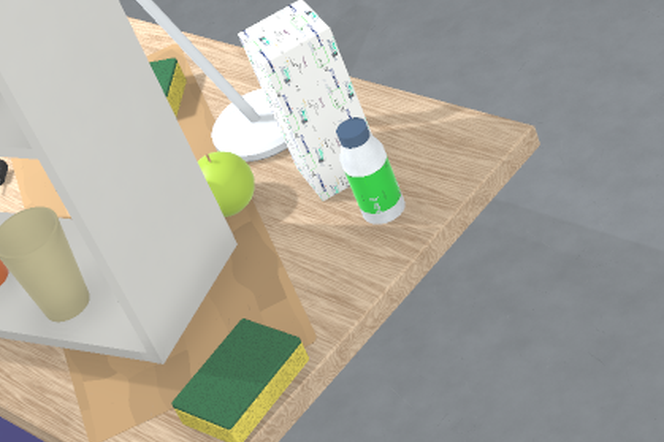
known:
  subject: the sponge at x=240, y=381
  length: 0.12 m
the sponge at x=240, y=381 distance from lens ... 1.56 m
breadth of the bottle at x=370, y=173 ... 0.04 m
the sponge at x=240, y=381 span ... 0.12 m
